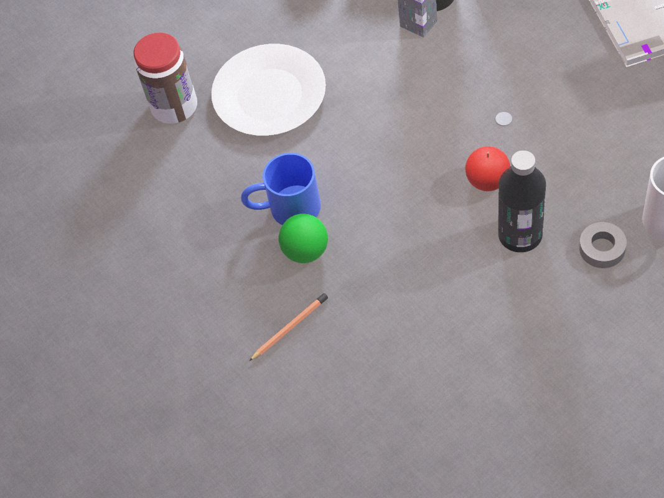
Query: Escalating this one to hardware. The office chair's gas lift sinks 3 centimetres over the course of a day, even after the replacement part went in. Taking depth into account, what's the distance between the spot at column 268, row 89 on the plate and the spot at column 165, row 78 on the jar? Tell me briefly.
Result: Just about 18 centimetres.
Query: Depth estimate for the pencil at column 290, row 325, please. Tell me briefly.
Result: 182 centimetres.
